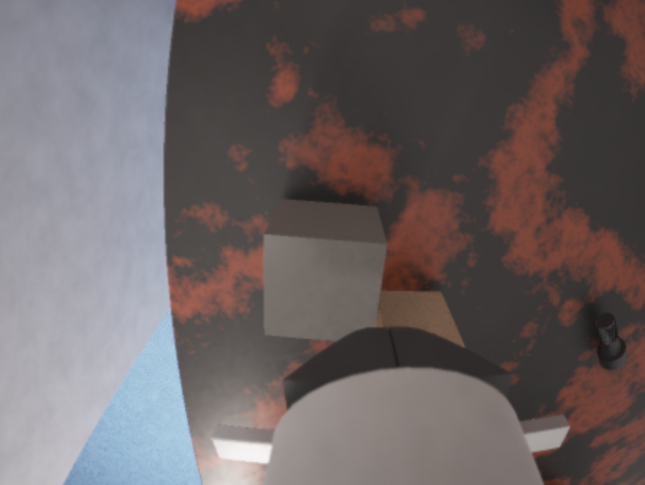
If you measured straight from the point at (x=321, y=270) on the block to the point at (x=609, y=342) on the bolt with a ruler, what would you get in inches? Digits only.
8.8
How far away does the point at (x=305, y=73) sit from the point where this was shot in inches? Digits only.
7.2
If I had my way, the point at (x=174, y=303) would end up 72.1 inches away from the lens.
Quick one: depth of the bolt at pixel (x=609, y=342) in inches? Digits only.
8.7
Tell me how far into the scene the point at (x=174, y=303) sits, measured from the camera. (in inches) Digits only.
9.5
